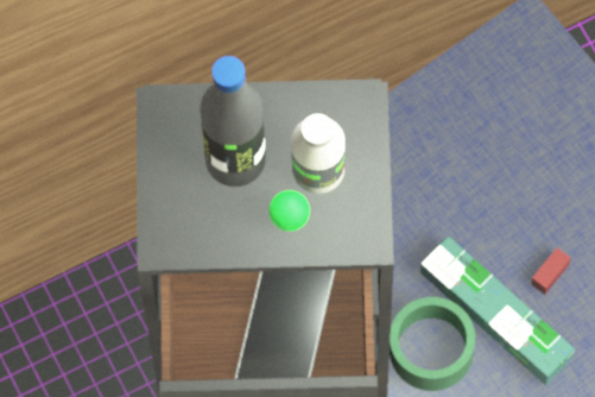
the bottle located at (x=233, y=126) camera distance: 3.26m
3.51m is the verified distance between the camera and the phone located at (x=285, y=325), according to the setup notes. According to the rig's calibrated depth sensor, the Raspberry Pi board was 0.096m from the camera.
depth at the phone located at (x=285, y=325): 3.51m
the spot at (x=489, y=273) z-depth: 3.85m
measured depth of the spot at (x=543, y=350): 3.82m
